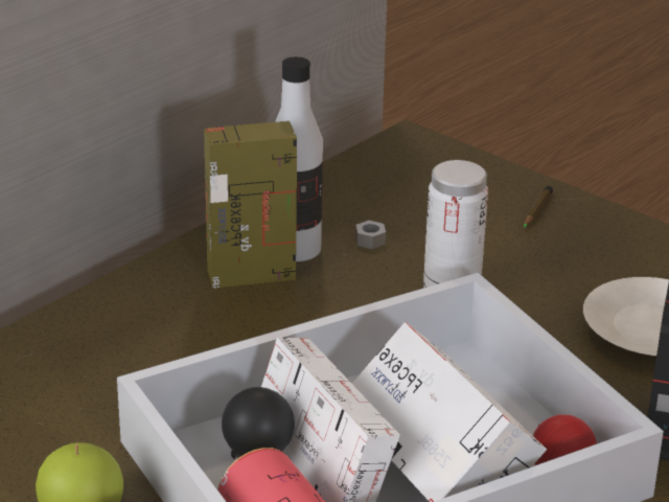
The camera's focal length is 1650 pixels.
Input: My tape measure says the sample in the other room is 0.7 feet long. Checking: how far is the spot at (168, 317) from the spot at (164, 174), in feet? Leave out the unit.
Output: 0.7
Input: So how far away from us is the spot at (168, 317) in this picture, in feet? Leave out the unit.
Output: 5.7
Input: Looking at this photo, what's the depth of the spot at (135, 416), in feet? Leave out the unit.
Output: 4.9
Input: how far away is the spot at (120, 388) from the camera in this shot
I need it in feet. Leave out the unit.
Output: 5
